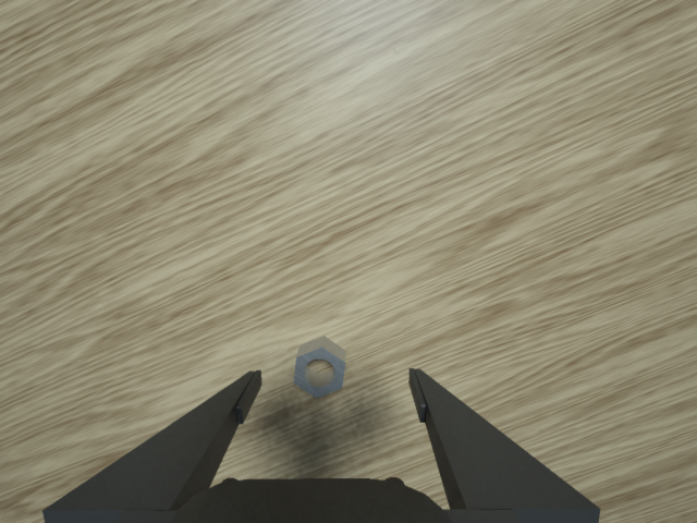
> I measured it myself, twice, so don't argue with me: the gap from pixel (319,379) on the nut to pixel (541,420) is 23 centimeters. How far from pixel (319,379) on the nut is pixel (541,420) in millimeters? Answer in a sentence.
From pixel (319,379) on the nut to pixel (541,420) it is 230 mm.
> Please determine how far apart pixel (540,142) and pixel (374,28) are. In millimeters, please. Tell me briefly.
As the crow flies, pixel (540,142) to pixel (374,28) is 165 mm.
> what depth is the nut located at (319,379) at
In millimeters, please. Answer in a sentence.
The camera is separated from the nut located at (319,379) by 322 mm.
